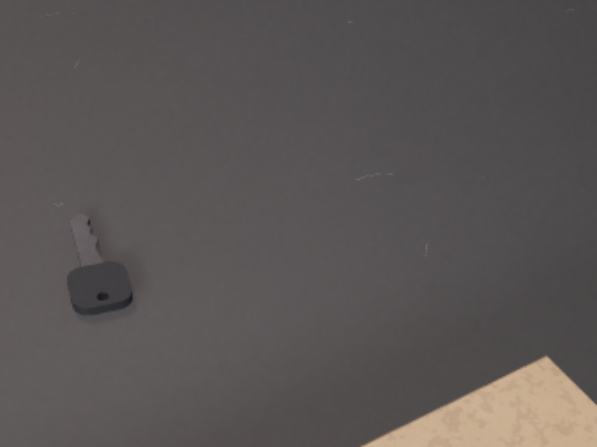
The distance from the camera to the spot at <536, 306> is 326 millimeters.
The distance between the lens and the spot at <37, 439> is 275 millimeters.
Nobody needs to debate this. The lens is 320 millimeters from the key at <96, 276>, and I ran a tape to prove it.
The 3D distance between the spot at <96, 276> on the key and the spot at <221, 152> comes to 85 millimeters.
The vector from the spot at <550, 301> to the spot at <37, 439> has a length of 175 millimeters.
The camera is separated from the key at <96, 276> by 320 millimeters.
